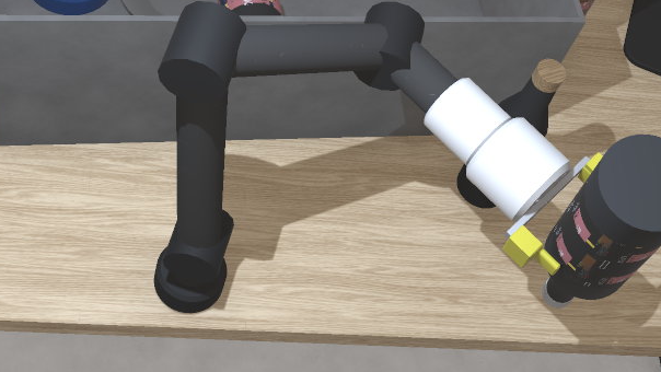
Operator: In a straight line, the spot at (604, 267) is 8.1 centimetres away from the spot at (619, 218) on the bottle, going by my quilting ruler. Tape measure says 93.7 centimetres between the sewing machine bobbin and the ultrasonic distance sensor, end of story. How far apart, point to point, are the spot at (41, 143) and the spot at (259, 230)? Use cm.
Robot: 20.8 centimetres.
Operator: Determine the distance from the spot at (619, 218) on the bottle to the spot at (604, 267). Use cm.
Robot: 8.1 centimetres.
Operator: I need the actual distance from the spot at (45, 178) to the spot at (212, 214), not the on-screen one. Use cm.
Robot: 21.9 centimetres.
